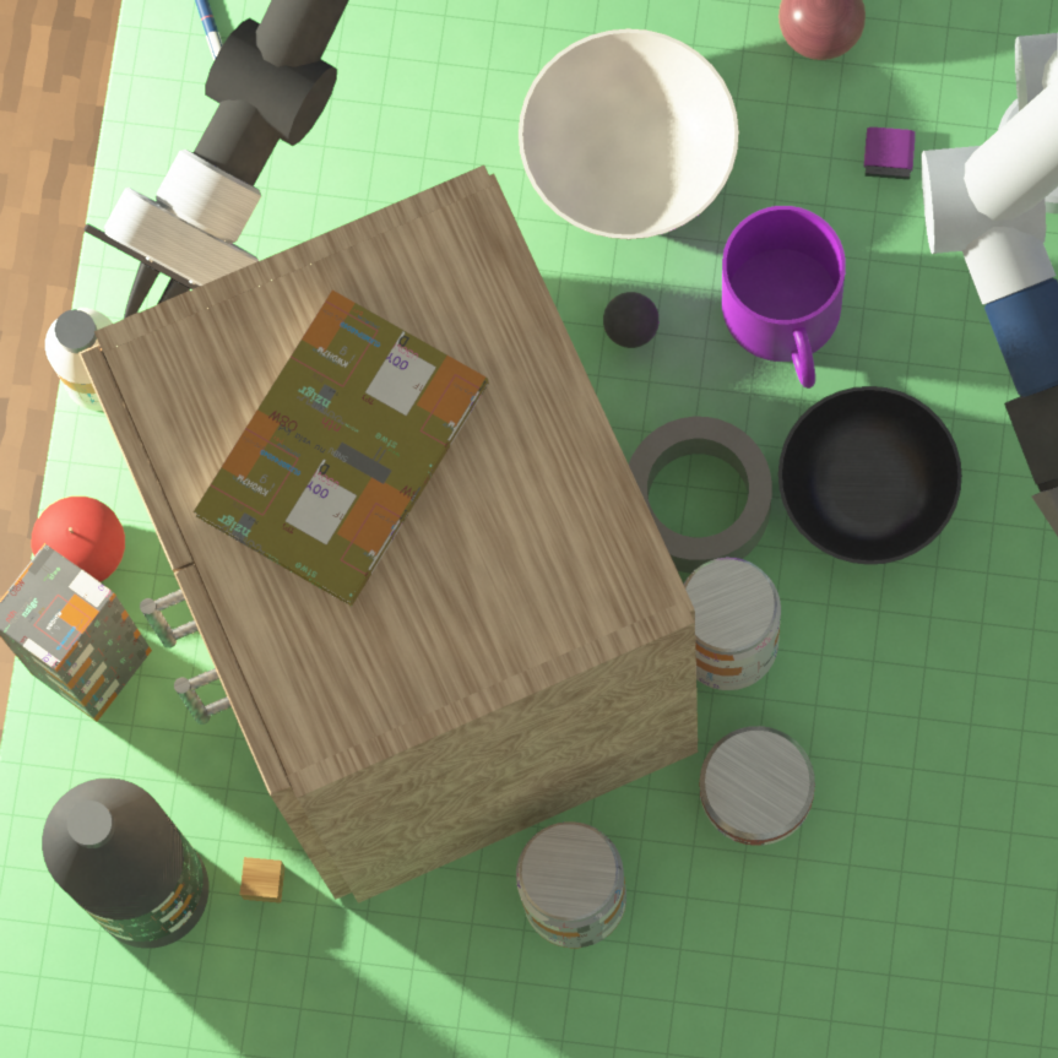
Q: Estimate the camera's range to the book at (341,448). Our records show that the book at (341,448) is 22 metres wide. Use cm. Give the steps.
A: 22 metres can't be right, so I'll go by the picture.
Physical span ≈ 11.8 cm
Endpoints: (263, 399), (419, 495)
Span in pixels = √((419 − 263)² + (495 − 399)²) = 183 px
Focal length ≈ 4260 px
Distance = focal length × physical span / span in pixels = 4260 × 11.8 / 183 = 274.7 cm
